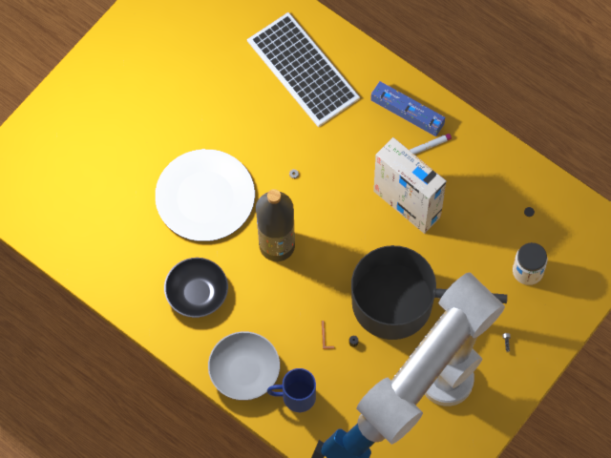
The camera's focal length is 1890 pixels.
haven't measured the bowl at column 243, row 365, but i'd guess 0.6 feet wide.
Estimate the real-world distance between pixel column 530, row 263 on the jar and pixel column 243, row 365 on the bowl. 2.4 feet
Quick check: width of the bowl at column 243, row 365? 0.5 feet
